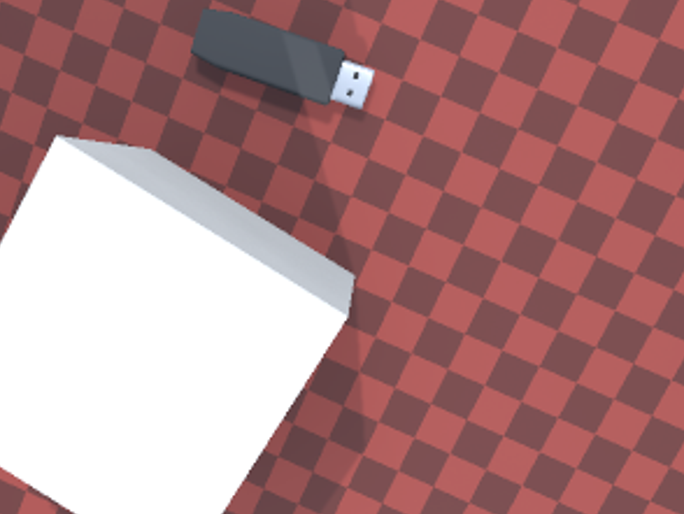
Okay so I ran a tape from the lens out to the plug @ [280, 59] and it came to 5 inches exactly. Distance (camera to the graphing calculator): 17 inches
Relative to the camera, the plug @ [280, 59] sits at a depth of 5 inches.
